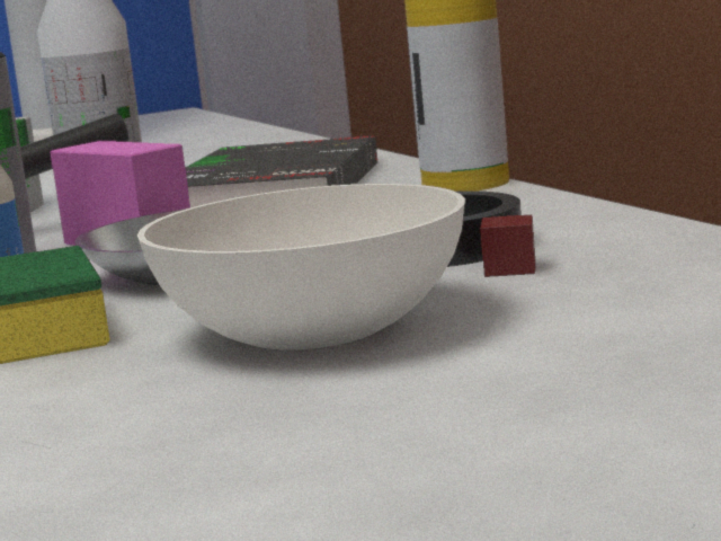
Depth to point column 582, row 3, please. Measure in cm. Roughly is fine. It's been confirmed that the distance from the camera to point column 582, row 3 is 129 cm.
129 cm
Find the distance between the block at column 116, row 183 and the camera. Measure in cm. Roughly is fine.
around 86 cm
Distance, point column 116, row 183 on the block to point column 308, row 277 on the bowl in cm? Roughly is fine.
around 33 cm
